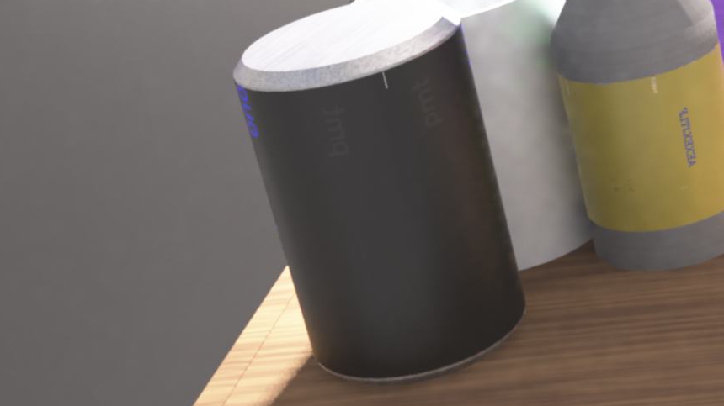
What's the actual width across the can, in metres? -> 0.072 meters, roughly.
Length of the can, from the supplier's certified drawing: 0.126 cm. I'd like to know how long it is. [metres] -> Roughly 0.126 meters. The 0.126 cm figure must have the wrong number or unit.
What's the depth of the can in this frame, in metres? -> 0.494 meters.
